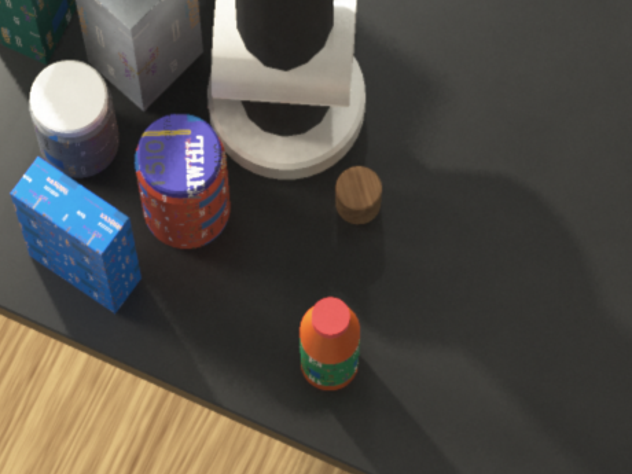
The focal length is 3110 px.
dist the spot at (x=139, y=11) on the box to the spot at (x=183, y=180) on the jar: 0.14 meters.
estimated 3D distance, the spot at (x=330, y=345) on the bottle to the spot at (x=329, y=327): 0.03 meters.
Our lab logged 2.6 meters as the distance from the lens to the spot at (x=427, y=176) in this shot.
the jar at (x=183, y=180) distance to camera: 2.44 meters.
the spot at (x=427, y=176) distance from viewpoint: 2.6 meters.
